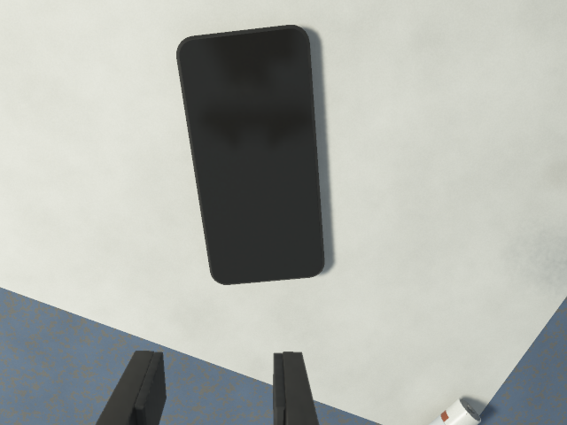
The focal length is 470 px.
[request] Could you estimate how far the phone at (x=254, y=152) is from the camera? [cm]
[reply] Around 26 centimetres.
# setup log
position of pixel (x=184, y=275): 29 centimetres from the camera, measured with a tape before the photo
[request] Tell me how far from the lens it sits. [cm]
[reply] I'll go with the given 29 centimetres.
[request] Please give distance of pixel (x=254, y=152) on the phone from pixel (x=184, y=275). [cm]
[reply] I get 9 centimetres.
